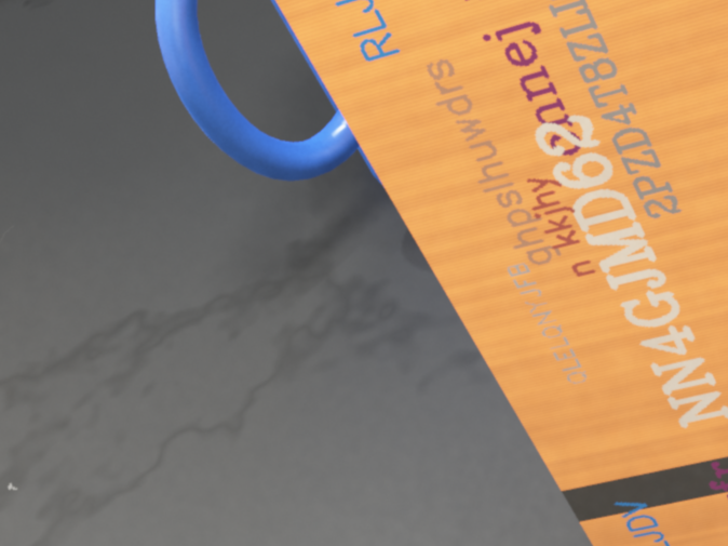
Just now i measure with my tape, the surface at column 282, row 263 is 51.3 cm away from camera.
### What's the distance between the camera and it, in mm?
The depth is 513mm.

